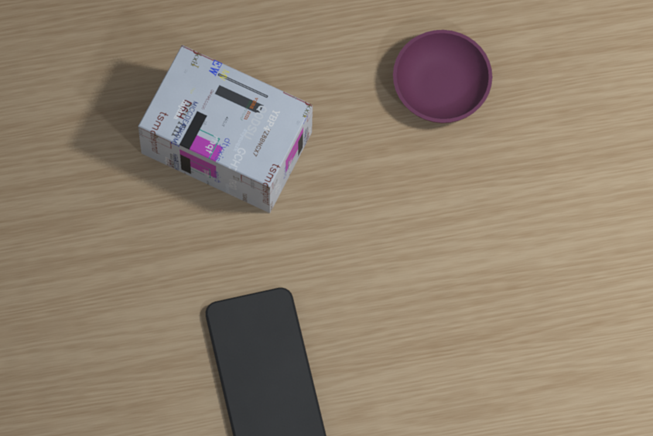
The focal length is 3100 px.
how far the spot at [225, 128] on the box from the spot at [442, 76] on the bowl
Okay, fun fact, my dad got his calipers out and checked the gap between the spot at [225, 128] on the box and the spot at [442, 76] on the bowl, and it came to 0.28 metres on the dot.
0.28 metres.
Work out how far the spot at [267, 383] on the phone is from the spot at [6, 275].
0.32 metres.
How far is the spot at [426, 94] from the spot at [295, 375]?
0.37 metres.
